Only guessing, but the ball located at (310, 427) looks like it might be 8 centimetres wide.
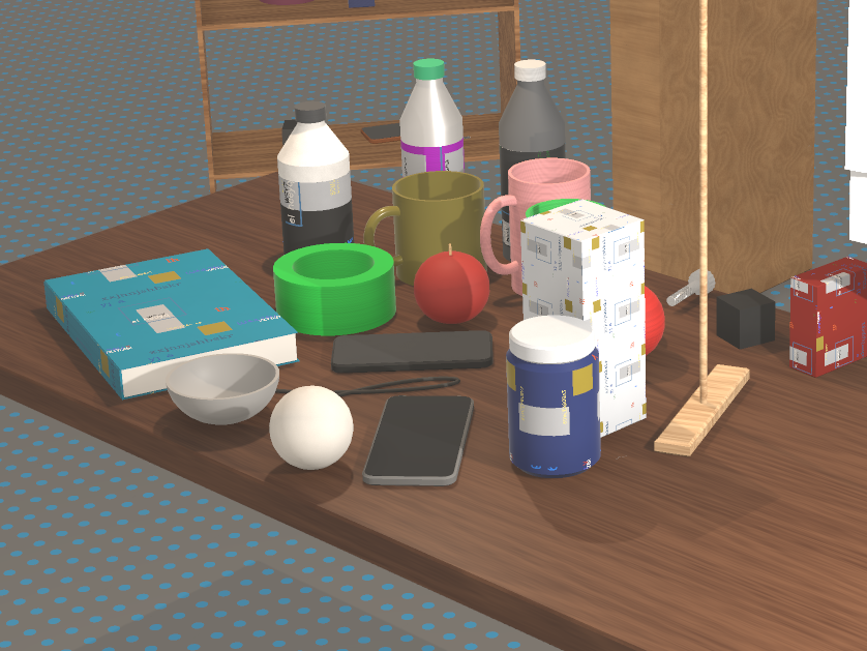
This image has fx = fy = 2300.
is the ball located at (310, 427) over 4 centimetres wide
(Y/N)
Y.
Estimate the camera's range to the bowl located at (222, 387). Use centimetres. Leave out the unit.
197
